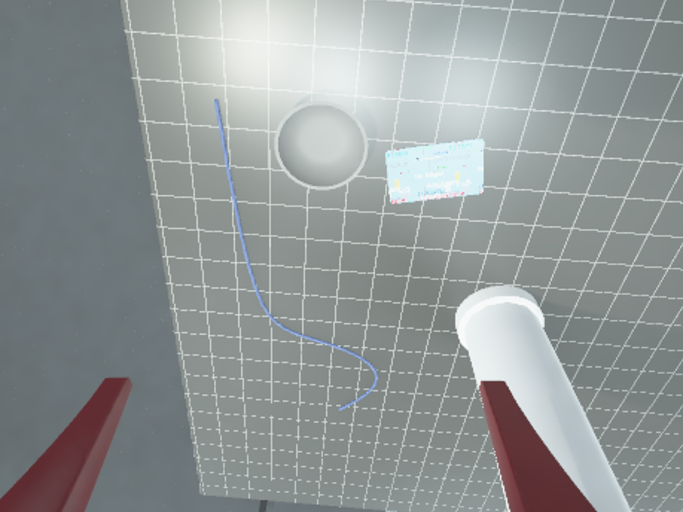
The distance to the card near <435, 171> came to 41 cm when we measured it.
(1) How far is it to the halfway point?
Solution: 20.5 cm
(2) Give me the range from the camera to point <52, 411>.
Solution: around 207.2 cm
